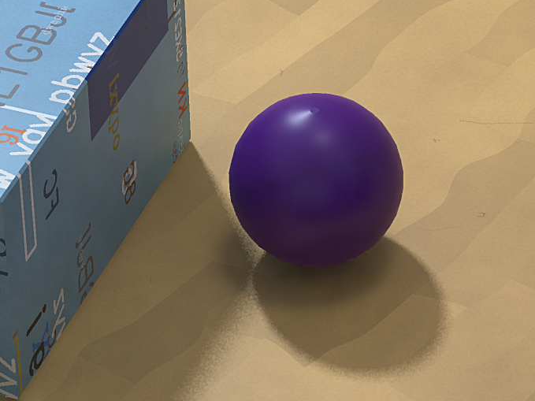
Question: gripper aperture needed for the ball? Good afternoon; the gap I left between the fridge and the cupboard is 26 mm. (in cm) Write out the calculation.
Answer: Depth ≈ 113.8 cm
Edges: (243, 134), (389, 225)
Span in the image = √((389 − 243)² + (225 − 134)²) = 172 px
Focal length ≈ 4110 px
True span = depth × span in the image / focal length = 113.8 × 172 / 4110 = 4.8 cm
